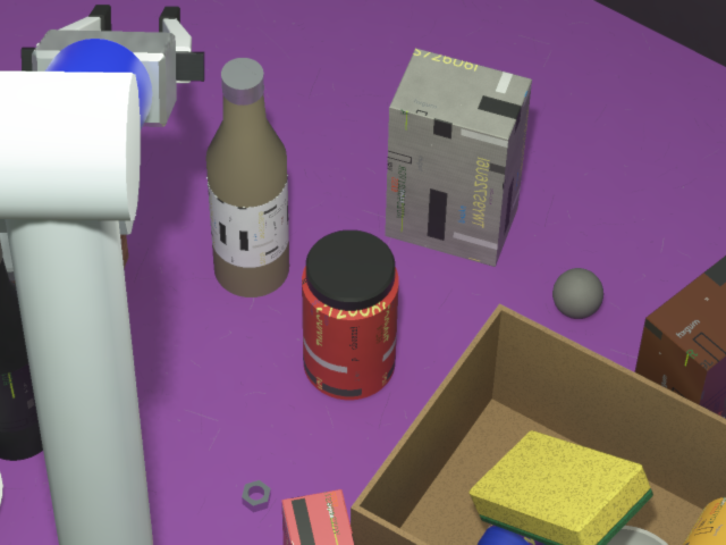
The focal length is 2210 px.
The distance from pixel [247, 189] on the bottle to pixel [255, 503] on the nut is 23 centimeters.
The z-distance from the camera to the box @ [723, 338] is 151.9 centimeters.
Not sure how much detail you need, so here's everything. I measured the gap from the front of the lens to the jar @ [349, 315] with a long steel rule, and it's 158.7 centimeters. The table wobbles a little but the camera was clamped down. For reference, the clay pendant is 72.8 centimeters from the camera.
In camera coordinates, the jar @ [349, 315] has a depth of 158.7 centimeters.
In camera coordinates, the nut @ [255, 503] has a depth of 161.4 centimeters.
